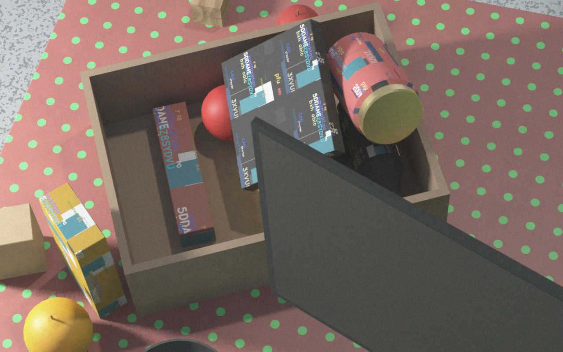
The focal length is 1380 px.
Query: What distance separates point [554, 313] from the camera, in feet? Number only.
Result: 4
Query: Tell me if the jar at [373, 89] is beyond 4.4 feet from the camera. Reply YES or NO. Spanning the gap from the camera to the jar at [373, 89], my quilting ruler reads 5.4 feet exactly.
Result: YES.
